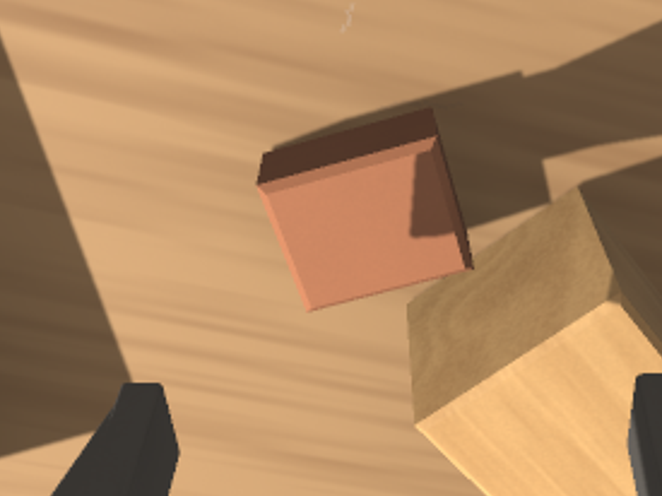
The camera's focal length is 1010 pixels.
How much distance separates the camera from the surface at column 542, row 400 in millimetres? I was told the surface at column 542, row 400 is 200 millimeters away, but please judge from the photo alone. 164
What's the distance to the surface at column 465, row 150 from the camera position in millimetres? 188
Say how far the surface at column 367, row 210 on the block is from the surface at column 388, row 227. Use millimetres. 5
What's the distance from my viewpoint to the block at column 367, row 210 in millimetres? 176
